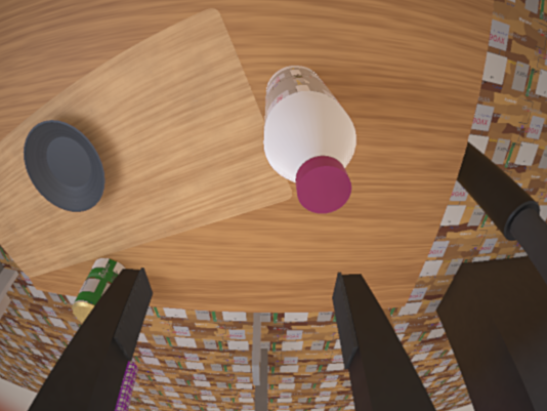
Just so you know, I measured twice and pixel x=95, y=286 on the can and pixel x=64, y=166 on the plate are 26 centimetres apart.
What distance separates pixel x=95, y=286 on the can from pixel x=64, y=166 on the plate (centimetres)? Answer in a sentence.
It comes to 26 centimetres.
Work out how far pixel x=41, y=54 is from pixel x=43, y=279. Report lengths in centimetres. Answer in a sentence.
It comes to 63 centimetres.
